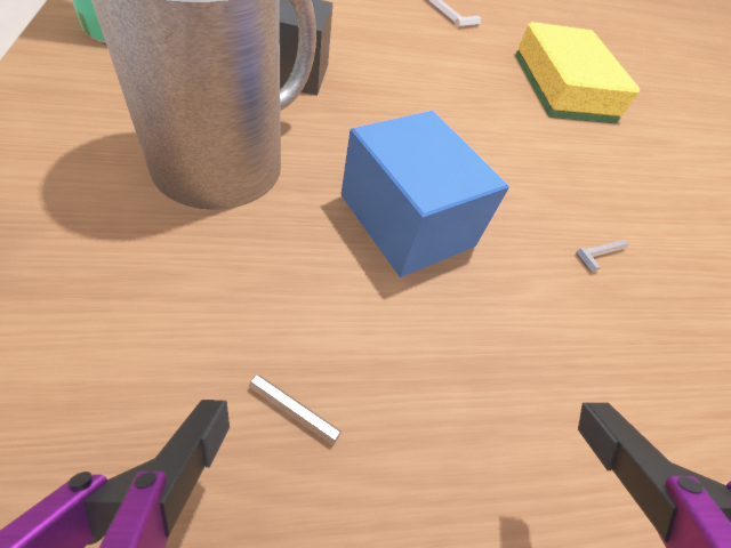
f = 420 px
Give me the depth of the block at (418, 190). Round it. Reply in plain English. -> The block at (418, 190) is at a depth of 19 centimeters.
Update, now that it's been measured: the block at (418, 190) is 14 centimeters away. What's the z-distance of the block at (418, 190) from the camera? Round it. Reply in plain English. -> Seen from the camera, the block at (418, 190) lies at a depth of 14 centimeters.
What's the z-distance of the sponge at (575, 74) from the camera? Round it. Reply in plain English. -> The distance between the lens and the sponge at (575, 74) is 24 centimeters.
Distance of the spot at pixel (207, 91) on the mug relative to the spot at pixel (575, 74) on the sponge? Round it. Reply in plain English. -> The vector from the spot at pixel (575, 74) on the sponge to the spot at pixel (207, 91) on the mug has a length of 21 centimeters.
